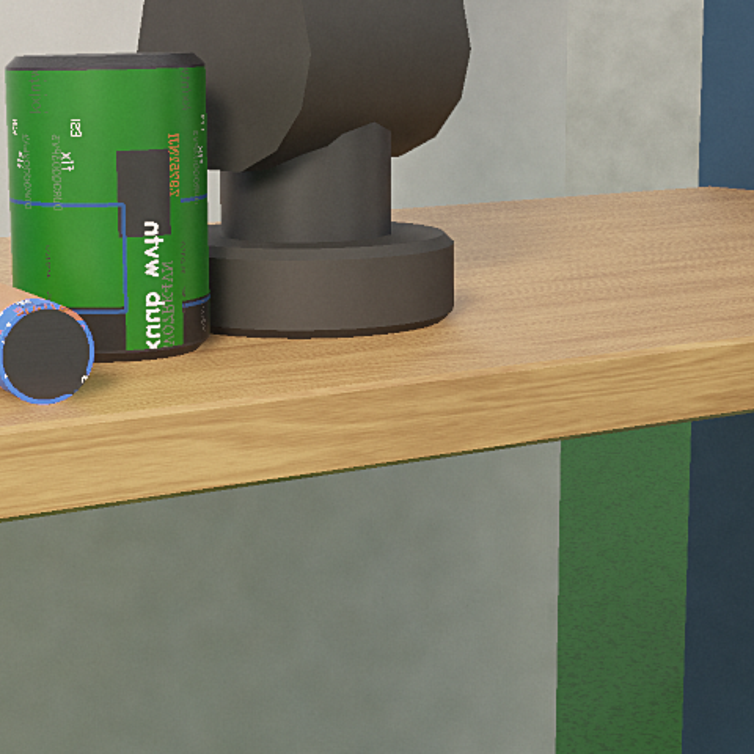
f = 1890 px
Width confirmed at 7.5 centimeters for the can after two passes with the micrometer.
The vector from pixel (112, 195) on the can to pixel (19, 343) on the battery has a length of 9.4 centimeters.
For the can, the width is 7.5 centimeters.
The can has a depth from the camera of 70 centimeters.
